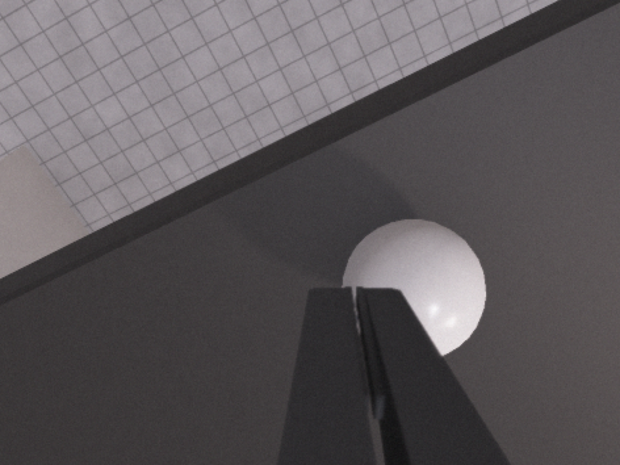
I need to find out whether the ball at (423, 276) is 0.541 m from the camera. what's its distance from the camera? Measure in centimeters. The distance from the camera to the ball at (423, 276) is 15.5 cm.
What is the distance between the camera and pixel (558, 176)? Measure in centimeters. The depth at pixel (558, 176) is 18.5 cm.
